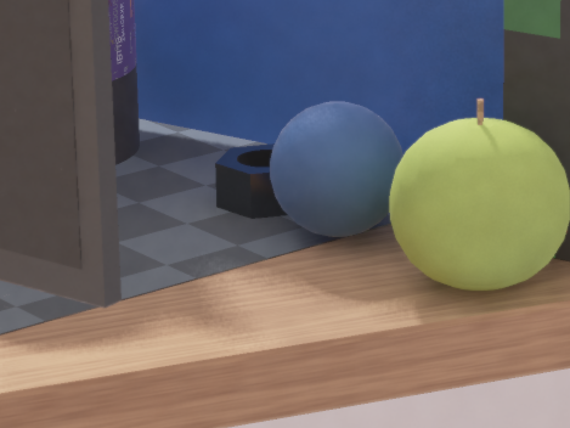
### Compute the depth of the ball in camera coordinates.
Approx. 44.6 inches.

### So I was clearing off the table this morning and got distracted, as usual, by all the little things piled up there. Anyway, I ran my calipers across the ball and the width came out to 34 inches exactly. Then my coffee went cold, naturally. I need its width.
Roughly 2 inches. The 34 inches figure must have the wrong number or unit.

